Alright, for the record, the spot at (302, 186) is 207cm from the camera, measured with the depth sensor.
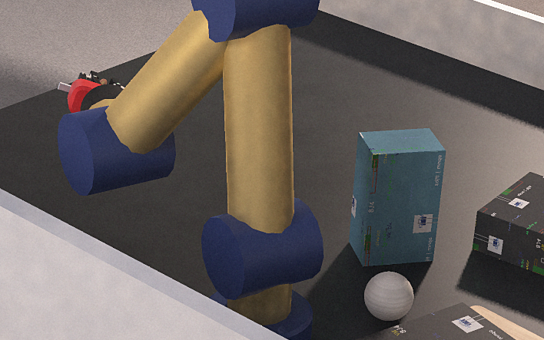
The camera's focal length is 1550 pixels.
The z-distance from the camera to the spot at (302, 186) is 207cm.
